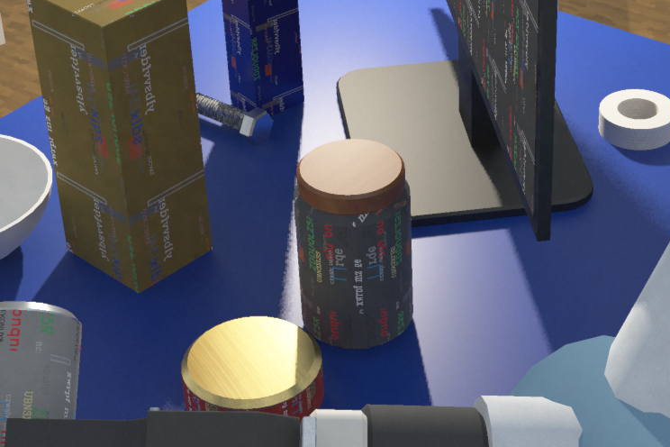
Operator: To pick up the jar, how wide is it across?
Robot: roughly 7.1 centimetres
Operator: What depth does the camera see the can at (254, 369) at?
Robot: About 96.1 centimetres.
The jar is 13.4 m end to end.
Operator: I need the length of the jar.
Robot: About 13.4 centimetres, going by the photo. Is 13.4 m a typo?
